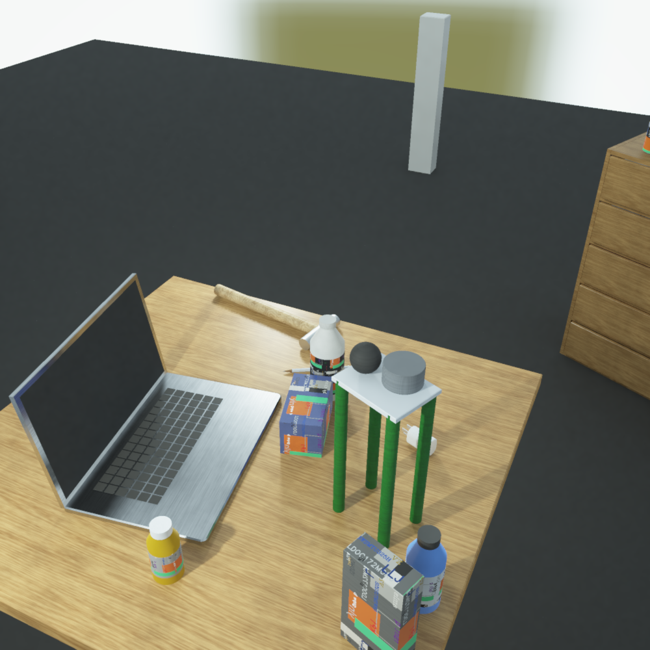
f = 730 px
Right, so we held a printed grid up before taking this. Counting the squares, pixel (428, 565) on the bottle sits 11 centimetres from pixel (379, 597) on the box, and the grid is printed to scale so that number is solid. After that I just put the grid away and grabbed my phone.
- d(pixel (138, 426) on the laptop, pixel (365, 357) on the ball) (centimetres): 50
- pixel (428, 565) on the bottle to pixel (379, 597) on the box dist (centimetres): 11
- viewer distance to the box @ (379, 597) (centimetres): 84
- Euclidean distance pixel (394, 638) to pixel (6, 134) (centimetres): 450
